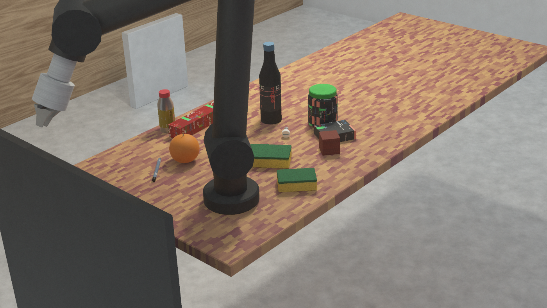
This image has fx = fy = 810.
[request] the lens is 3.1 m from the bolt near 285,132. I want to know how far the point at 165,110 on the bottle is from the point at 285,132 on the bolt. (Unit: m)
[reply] roughly 0.47 m
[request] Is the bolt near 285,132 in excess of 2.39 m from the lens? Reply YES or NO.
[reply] YES
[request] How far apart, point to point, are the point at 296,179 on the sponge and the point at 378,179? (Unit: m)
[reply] roughly 2.52 m
